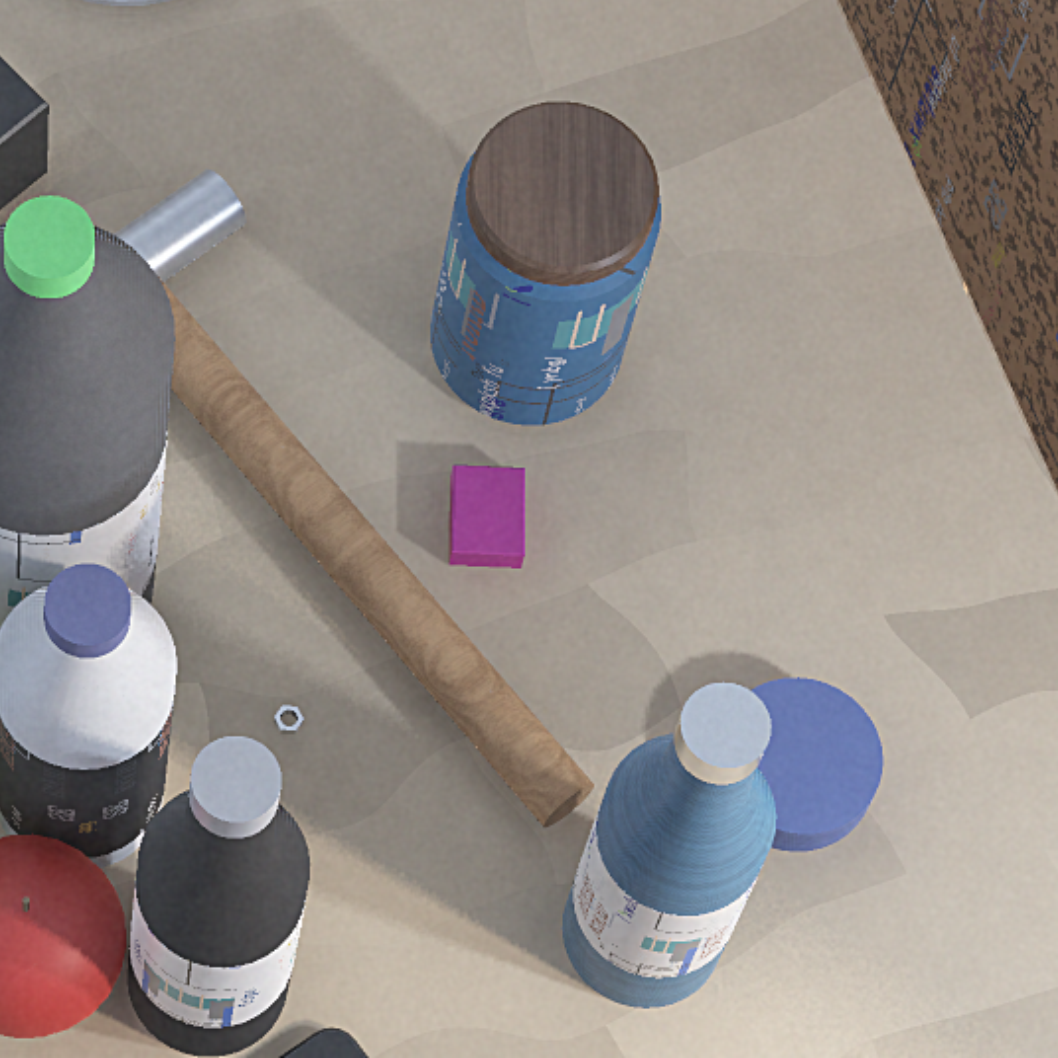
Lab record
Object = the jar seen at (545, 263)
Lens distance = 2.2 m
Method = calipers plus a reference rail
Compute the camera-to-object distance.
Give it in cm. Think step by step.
Depth ≈ 220.0 cm (your figure)
So the depth is 220.0 cm.
